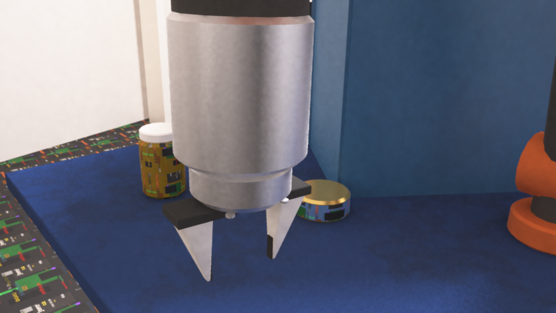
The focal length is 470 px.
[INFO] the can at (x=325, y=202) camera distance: 662 mm
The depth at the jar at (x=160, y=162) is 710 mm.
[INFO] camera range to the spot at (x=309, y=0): 221 mm
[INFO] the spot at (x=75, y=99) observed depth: 3404 mm
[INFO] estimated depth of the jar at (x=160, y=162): 710 mm
